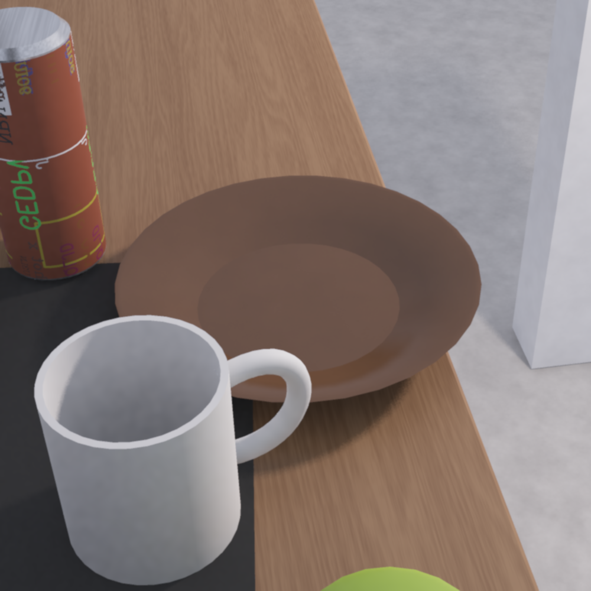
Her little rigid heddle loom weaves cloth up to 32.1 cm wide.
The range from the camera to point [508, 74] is 264.8 cm.
